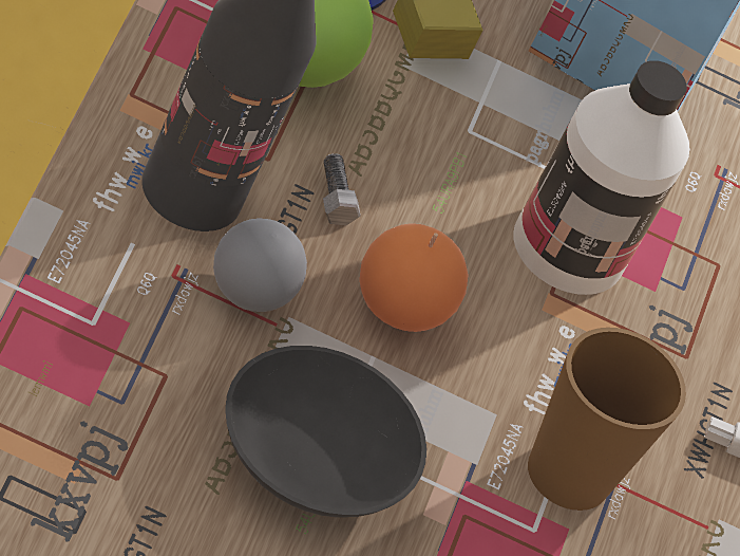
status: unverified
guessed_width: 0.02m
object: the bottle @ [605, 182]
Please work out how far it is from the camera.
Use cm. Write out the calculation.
Real span ≈ 6.9 cm
Edges: (557, 145), (662, 204)
Span in the image = sqrt((662 - 557)^2 + (204 - 145)^2) = 120 px
Focal length ≈ 4200 px
Distance from the camera = focal length * real span / span in the image = 4200 * 6.9 / 120 = 241.5 cm
